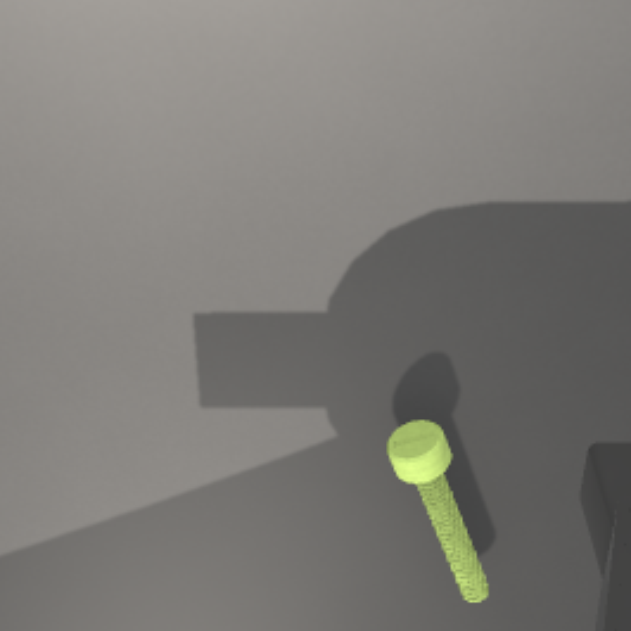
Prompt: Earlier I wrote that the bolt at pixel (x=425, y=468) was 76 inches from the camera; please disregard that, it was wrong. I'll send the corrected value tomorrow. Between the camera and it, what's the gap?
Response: around 5 inches

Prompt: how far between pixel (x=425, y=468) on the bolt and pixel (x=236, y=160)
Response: around 2 inches

